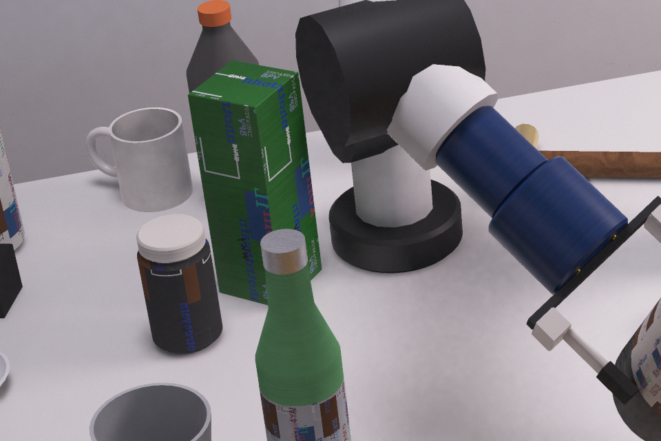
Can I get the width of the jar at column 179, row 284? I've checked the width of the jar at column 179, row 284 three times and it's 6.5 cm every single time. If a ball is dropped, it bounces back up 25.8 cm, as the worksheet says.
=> 6.5 cm
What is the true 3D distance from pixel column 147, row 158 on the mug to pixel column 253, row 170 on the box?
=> 25.2 cm
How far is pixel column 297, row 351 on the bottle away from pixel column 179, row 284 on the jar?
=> 28.3 cm
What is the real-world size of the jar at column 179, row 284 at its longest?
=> 12.9 cm
